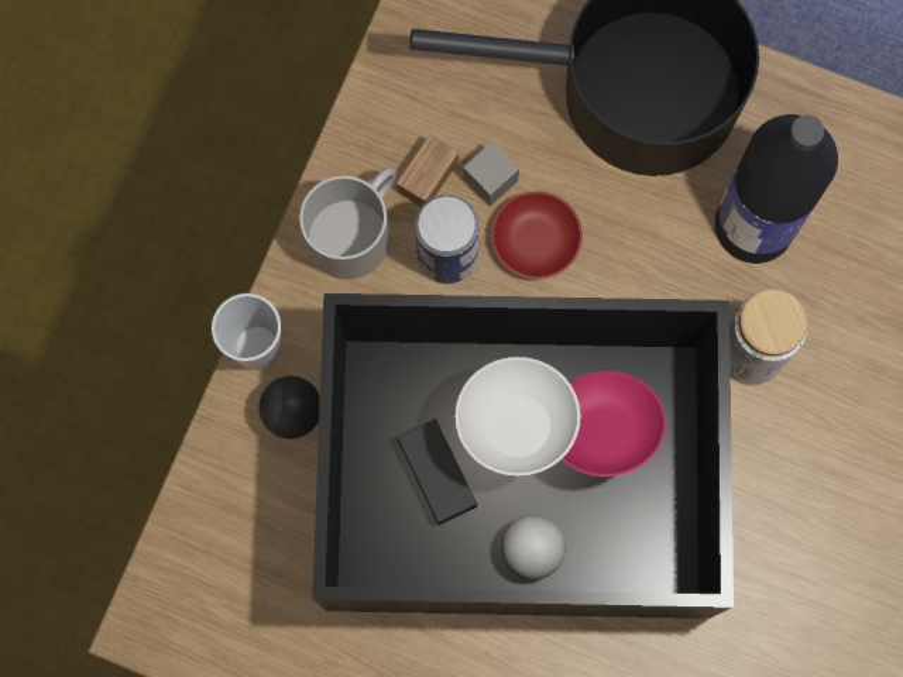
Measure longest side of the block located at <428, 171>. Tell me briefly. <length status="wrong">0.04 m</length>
Along its longest axis, the block located at <428, 171> measures 0.07 m.
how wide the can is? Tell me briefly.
The physical width of the can comes out to 0.06 m.
